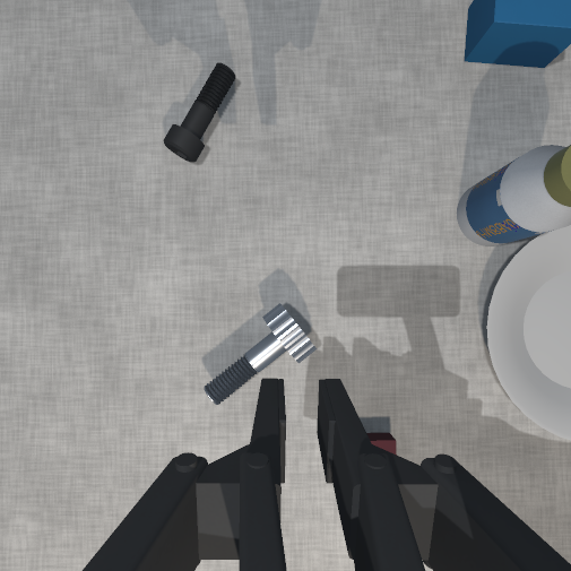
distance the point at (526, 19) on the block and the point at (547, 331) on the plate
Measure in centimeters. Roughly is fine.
20 centimeters.
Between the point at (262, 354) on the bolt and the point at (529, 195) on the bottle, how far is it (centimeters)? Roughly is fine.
17 centimeters.
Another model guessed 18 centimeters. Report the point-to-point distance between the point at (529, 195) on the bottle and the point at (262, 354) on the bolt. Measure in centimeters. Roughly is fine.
17 centimeters.
